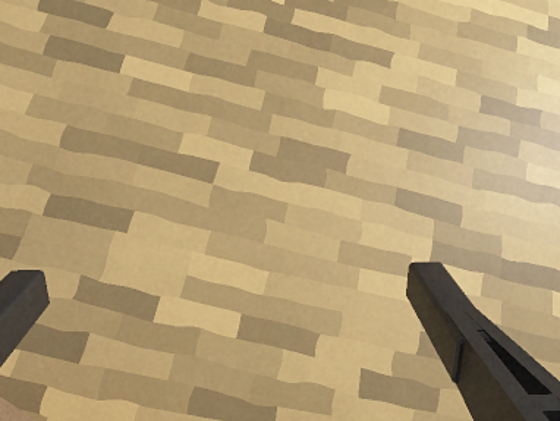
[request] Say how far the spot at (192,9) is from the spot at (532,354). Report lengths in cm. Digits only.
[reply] 30.3
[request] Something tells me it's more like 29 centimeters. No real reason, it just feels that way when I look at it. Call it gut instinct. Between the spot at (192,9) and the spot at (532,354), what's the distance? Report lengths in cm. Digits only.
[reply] 30.3
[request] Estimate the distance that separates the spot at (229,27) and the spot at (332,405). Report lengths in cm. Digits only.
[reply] 24
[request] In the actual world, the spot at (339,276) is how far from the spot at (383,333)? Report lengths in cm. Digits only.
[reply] 4
